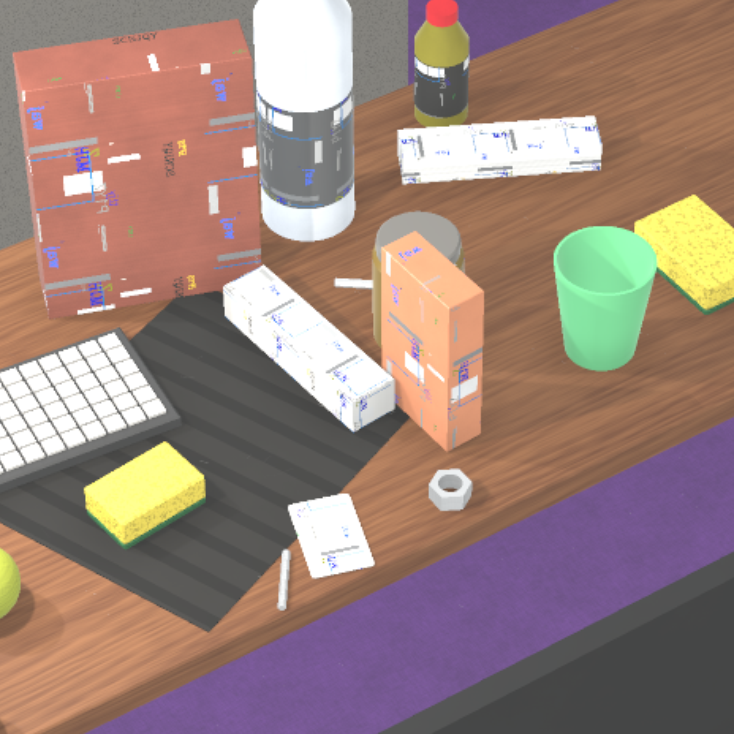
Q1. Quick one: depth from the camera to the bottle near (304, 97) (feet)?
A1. 8.4 ft.

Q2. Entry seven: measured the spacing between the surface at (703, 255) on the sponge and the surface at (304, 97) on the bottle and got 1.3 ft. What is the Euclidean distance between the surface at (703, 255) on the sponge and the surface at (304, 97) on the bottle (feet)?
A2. 1.3 ft.

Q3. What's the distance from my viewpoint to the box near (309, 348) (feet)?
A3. 8.3 ft.

